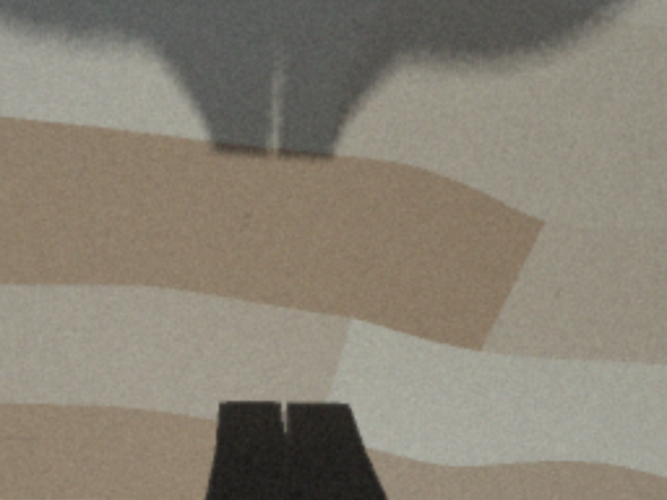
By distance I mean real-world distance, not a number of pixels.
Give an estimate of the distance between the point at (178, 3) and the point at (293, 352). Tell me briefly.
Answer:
Around 5.5 cm, point to point.
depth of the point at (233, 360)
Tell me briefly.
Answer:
Somewhere near 13.7 cm.
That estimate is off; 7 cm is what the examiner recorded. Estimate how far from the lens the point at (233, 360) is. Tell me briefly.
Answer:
Depth: 7 cm.
